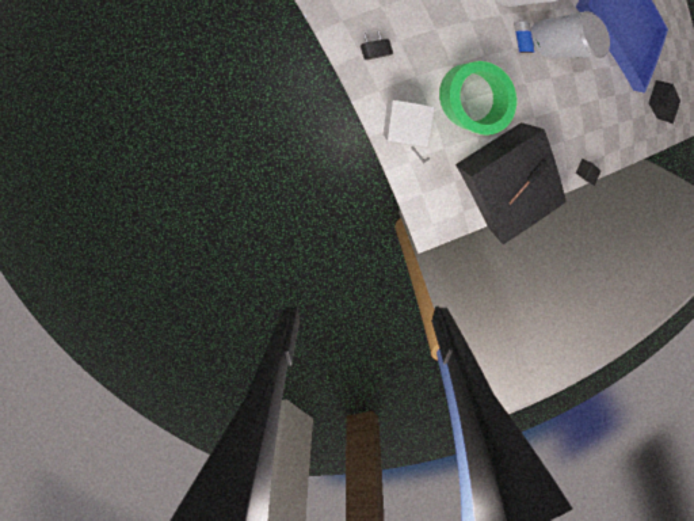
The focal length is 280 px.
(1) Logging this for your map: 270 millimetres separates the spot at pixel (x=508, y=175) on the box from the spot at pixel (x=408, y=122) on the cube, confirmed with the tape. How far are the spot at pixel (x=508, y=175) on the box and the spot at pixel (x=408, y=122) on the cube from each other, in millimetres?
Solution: 270 millimetres
